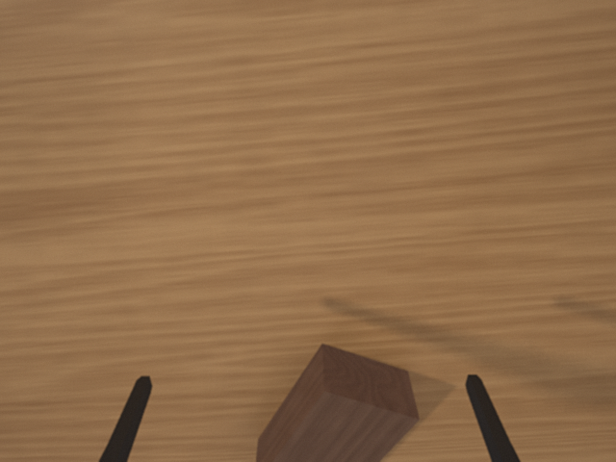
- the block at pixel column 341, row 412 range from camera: 16.1 cm.
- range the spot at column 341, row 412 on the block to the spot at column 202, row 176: 9.6 cm.
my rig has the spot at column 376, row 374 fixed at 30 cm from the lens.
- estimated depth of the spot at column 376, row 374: 30 cm.
